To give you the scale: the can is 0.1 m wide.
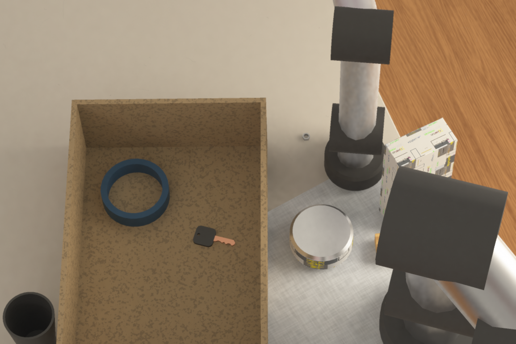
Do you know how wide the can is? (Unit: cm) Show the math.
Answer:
Actual size: about 10.0 cm (from the question)
There's nothing to calculate: the width is 10.0 cm.
